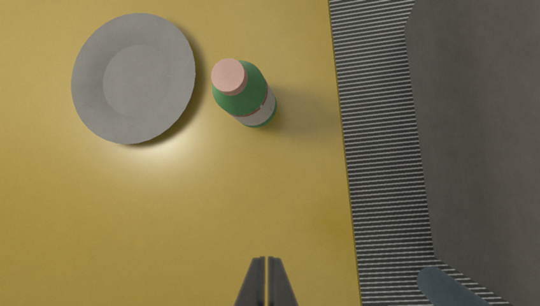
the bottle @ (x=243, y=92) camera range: 12.9 in
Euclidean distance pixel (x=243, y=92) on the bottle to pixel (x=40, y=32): 13.6 in
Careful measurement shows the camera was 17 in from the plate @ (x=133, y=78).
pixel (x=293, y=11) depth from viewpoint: 16.2 in
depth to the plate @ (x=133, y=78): 17 in
